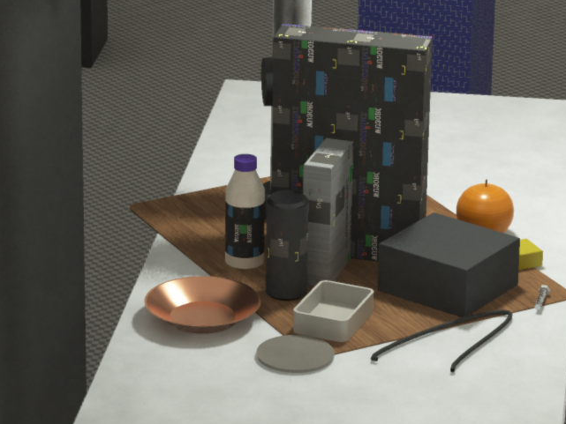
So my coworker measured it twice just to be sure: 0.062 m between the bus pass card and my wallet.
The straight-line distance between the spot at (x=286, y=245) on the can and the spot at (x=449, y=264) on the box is 0.2 m.
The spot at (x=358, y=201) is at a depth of 3.7 m.
